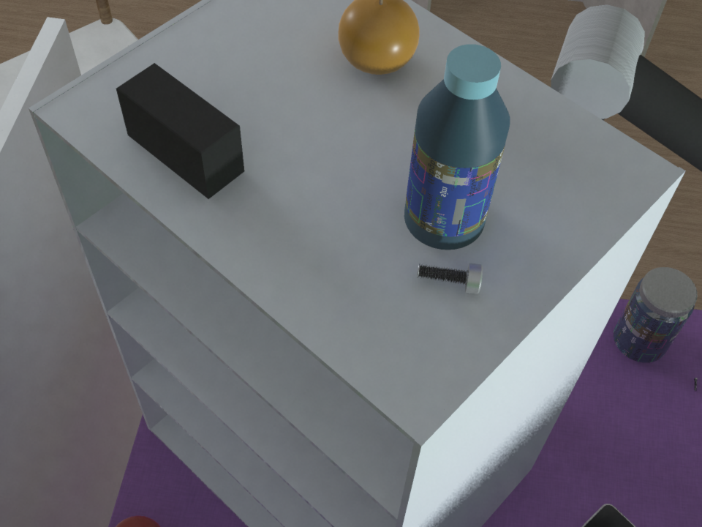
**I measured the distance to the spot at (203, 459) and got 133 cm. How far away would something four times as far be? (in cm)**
532cm.

